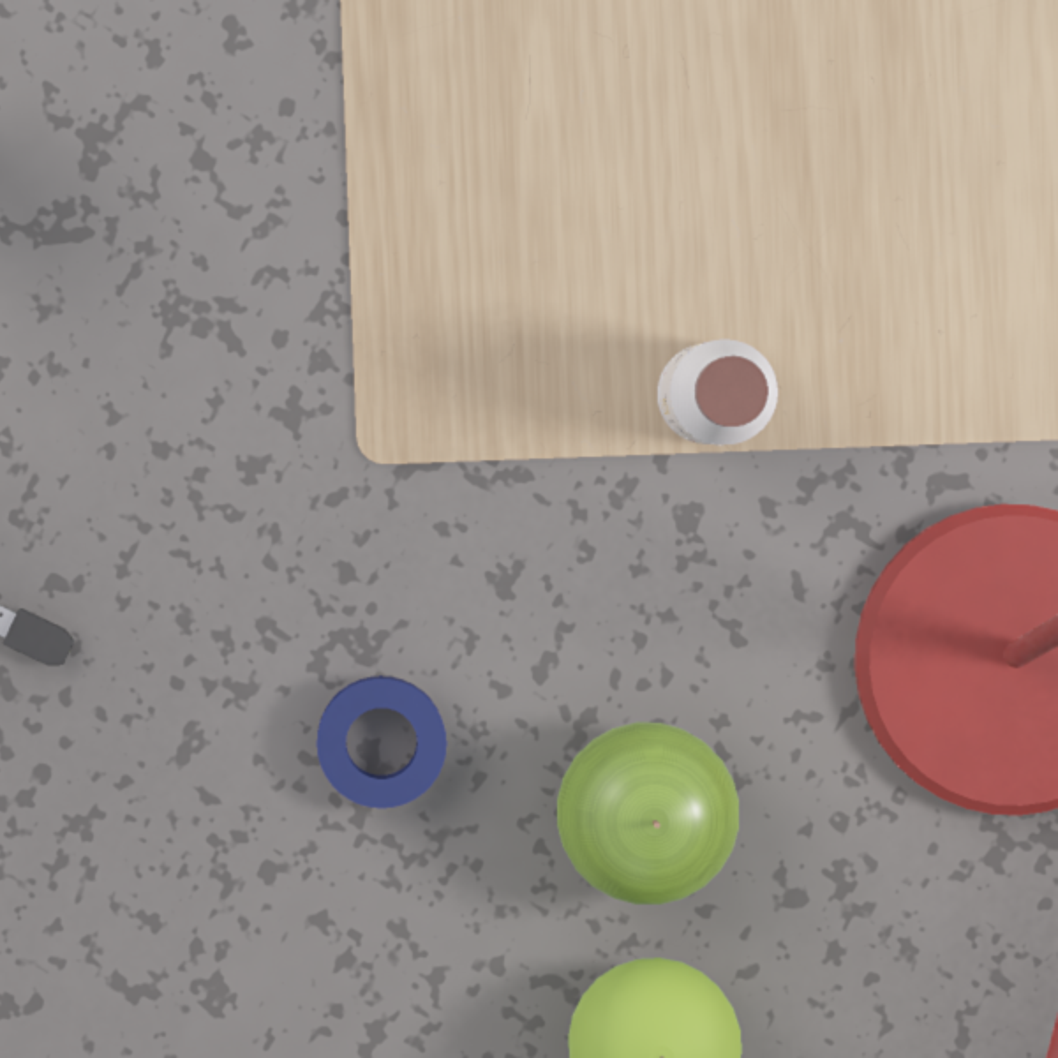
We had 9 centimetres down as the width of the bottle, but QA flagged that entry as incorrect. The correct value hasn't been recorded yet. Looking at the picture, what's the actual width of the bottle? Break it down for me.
Depth: about 150.7 cm
Edge pixels: (717, 341), (717, 443)
Size in pixels = 443 - 341 = 102 px
Focal length: about 3540 px
Physical size = depth * size in pixels / focal length = 150.7 * 102 / 3540 = 4.3 cm
